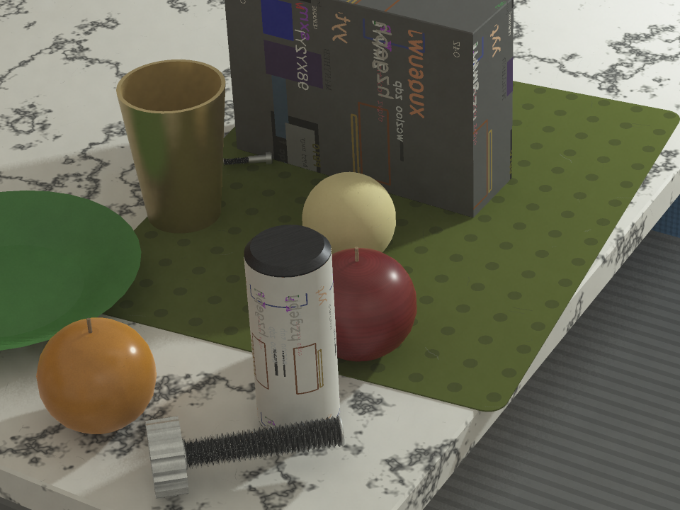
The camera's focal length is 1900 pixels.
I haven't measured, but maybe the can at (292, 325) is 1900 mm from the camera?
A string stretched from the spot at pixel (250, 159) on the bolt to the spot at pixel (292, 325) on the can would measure 346 mm.
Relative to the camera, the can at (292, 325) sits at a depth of 1150 mm.
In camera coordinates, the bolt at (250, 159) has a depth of 1474 mm.
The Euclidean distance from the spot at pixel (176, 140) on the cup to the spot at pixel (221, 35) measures 330 mm.
